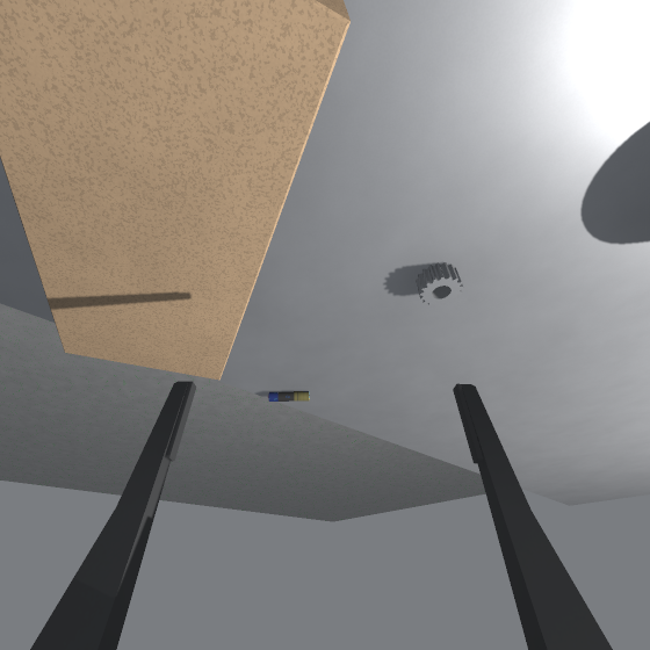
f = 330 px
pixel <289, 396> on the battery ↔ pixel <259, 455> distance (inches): 102.5
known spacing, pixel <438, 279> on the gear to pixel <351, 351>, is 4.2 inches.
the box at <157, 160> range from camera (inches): 4.2
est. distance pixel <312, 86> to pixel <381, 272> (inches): 5.1
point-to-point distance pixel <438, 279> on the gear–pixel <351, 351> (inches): 4.2
